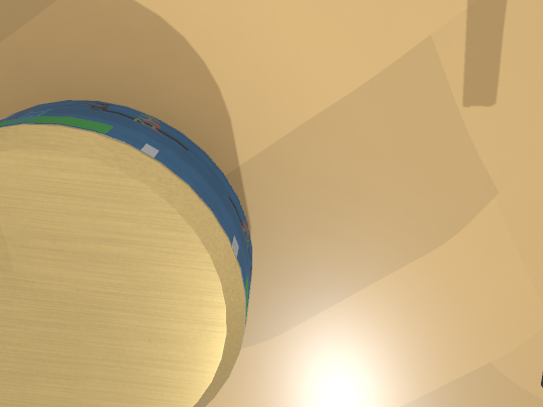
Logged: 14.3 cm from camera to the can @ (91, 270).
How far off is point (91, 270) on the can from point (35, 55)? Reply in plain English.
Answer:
Point (91, 270) on the can and point (35, 55) are 6.9 cm apart.
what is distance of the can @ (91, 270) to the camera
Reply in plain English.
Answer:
The can @ (91, 270) is at a depth of 14.3 cm.
